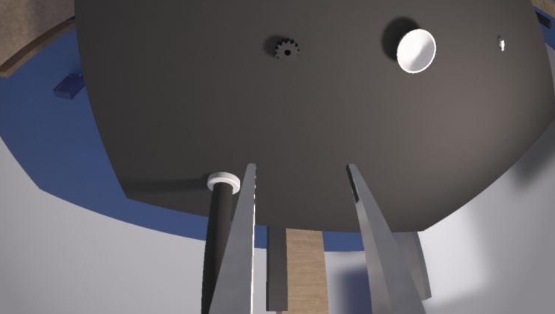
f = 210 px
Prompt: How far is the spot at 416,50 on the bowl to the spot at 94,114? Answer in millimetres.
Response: About 686mm

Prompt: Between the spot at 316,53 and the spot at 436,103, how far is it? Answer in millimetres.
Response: About 307mm

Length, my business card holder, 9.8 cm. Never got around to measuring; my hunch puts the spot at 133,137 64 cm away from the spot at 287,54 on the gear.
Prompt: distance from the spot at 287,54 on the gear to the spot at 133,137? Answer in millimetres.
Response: About 405mm

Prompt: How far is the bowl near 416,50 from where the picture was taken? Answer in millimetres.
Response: About 286mm

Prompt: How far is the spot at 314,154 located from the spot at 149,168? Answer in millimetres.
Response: About 452mm

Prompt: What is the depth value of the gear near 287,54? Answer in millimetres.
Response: About 297mm

